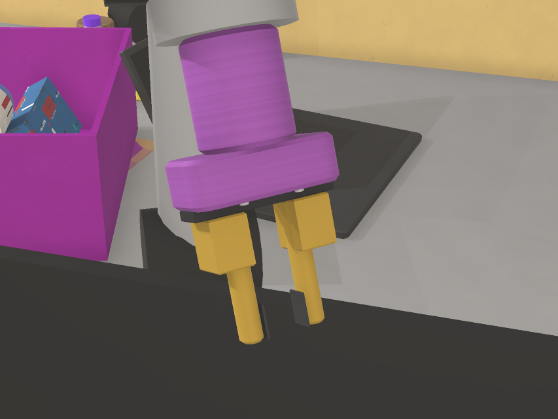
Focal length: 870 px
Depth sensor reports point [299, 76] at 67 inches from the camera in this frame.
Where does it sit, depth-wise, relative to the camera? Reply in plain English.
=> I'll go with the given 67 inches.
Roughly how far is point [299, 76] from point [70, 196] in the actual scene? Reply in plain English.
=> 29.2 inches
